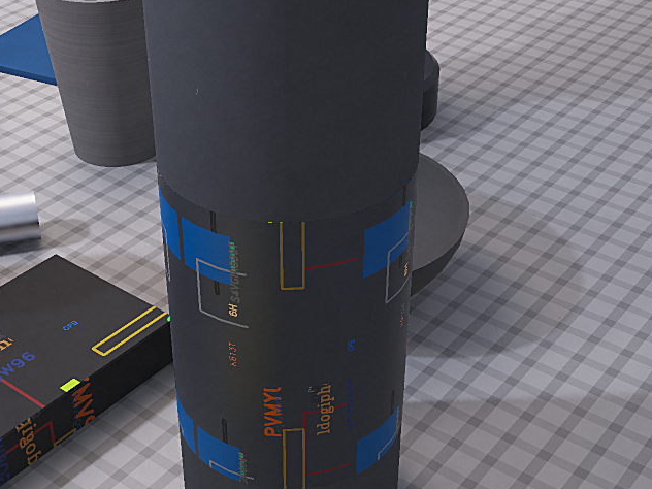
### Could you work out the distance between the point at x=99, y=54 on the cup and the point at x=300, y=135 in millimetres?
330 millimeters

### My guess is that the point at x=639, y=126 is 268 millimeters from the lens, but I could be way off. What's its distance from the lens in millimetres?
720 millimeters

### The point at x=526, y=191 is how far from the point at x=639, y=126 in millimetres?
116 millimeters

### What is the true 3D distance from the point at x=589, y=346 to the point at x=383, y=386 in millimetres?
175 millimeters

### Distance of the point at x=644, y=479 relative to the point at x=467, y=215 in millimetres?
150 millimeters

